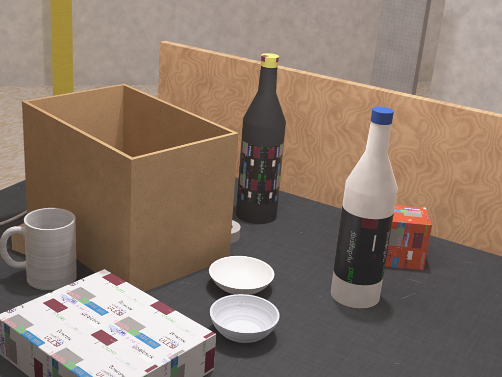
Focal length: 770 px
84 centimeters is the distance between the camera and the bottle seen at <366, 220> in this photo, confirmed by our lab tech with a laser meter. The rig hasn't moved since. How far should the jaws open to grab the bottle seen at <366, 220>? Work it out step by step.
Distance = 84.0 cm (your figure)
Edge pixels: (343, 203), (394, 210)
Size in pixels = √((394 - 343)² + (210 - 203)²) = 51 px
Actual size = distance · size in pixels / focal length = 84.0 · 51 / 770 = 5.6 cm
